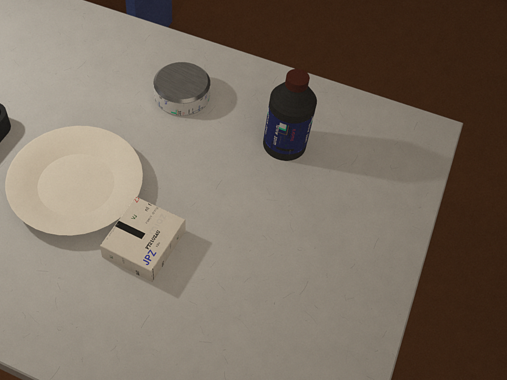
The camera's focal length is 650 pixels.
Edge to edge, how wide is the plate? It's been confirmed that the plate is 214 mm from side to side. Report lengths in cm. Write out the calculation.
Actual span ≈ 21.4 cm (your figure)
No estimate is needed, so the answer is 21.4 cm.
